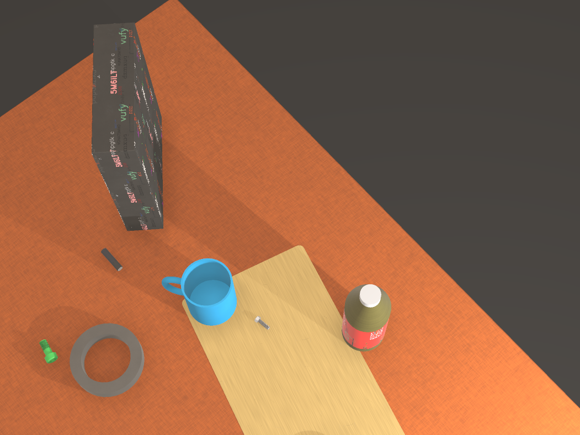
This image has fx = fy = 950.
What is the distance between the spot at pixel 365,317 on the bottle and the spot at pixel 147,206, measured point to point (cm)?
39
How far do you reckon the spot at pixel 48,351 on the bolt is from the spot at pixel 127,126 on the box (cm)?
40
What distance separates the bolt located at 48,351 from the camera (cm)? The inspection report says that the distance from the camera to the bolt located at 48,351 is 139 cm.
139
